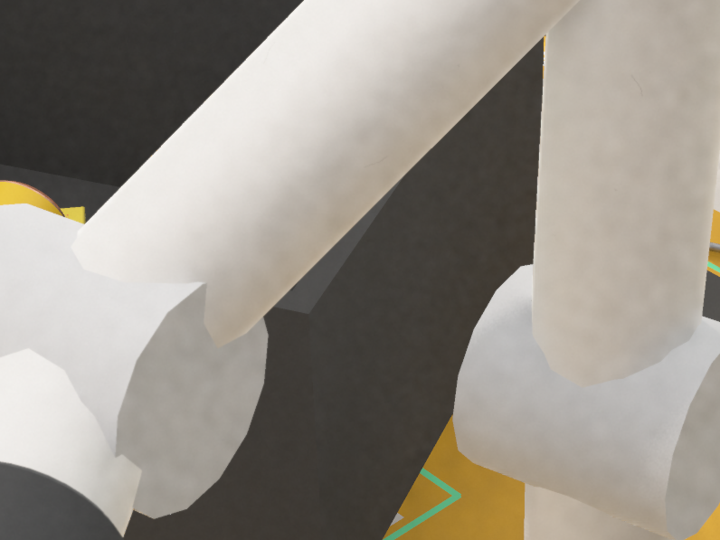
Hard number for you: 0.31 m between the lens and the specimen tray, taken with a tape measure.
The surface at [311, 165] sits 0.64 m from the camera.
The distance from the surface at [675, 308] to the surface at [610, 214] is 0.05 m.
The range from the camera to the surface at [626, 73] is 0.67 m.
